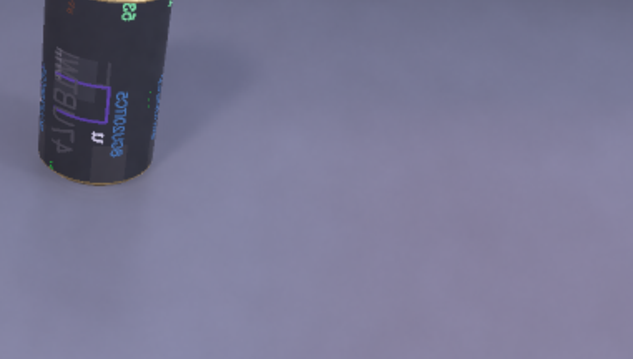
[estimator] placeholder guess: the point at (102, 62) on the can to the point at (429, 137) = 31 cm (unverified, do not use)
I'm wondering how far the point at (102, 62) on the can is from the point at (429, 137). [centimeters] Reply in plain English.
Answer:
Just about 25.5 cm.
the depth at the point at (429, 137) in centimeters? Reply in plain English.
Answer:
I'd say 67.3 cm.
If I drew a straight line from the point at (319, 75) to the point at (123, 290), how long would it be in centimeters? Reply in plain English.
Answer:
About 27.8 cm.
